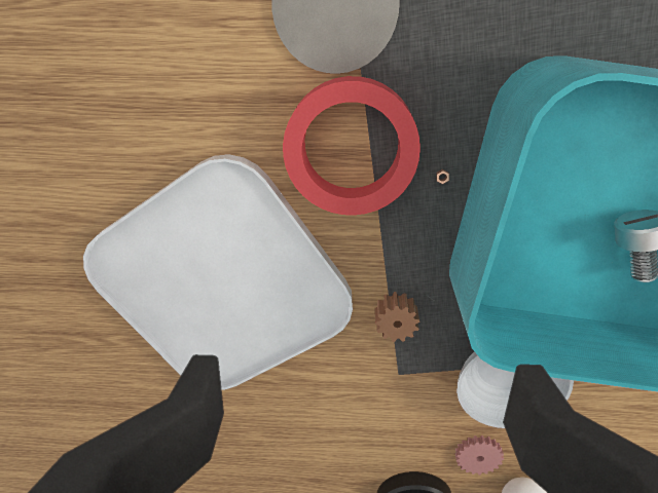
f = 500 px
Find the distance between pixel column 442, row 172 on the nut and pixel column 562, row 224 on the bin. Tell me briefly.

About 4.5 inches apart.

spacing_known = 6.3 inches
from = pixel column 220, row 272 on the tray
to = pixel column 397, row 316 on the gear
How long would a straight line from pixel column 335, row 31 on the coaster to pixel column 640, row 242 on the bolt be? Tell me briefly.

10.6 inches

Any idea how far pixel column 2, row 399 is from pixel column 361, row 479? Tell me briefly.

It comes to 15.7 inches.

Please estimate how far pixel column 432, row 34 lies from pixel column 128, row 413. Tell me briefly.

Straight line: 18.6 inches.

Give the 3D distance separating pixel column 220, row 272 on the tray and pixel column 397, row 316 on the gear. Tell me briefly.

I get 6.3 inches.

